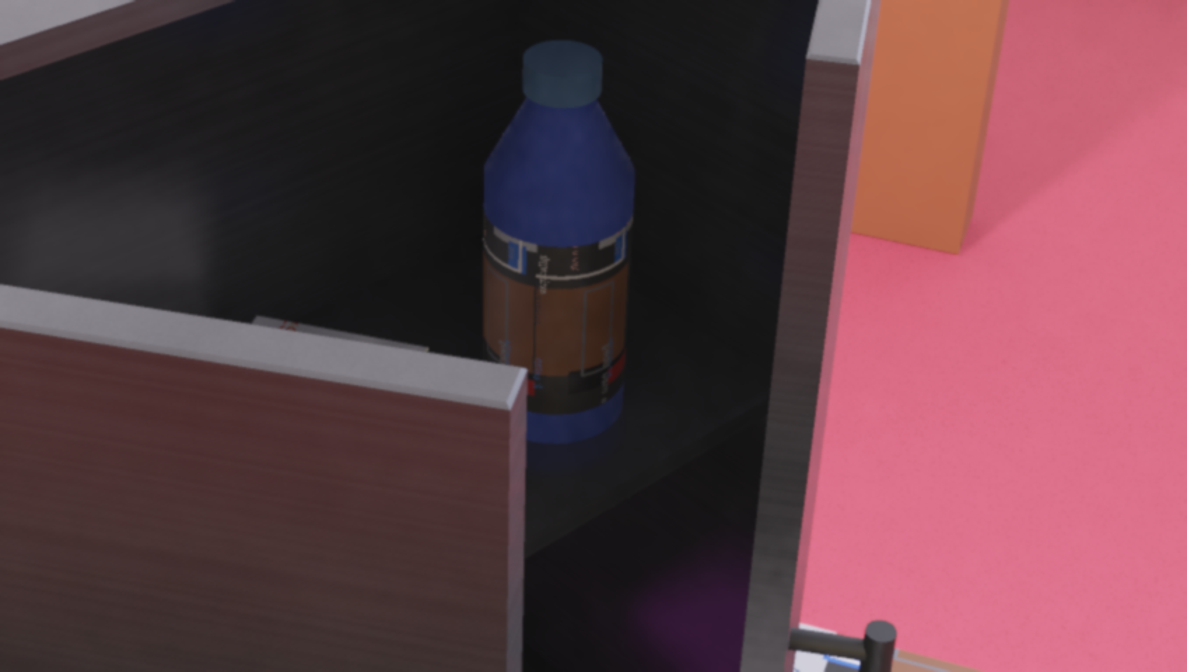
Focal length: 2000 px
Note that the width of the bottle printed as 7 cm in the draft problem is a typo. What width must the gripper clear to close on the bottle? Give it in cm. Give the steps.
Distance ≈ 79.1 cm
Endpoints: (483, 240), (630, 243)
Apparent size = √((630 − 483)² + (243 − 240)²) = 147 px
True size = distance × apparent size ÷ focal length = 79.1 × 147 ÷ 2000 = 5.8 cm
